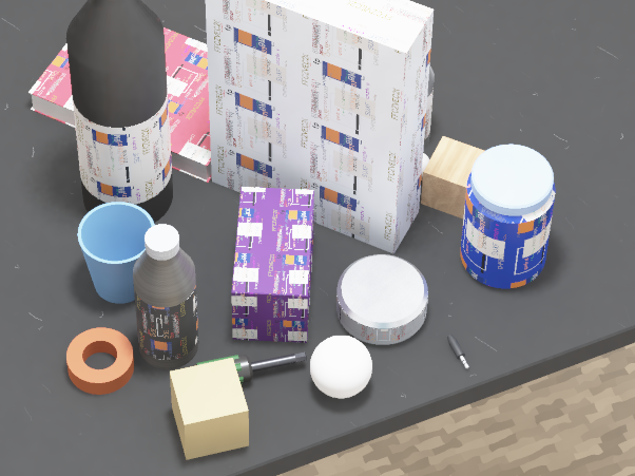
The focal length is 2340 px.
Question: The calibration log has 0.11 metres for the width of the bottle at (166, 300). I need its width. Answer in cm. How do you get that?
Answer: Physical size ≈ 11.0 cm (as stated)
Answer: 11.0 cm
